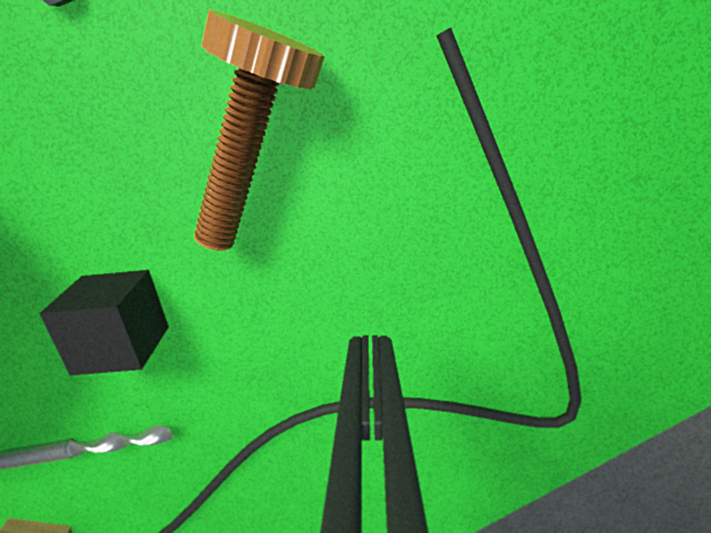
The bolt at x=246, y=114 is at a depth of 157 mm.
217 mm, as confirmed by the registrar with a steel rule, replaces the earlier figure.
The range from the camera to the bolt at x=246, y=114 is 217 mm.
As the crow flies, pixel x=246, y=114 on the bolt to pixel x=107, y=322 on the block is 140 mm.
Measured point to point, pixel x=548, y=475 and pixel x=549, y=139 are 273 mm apart.
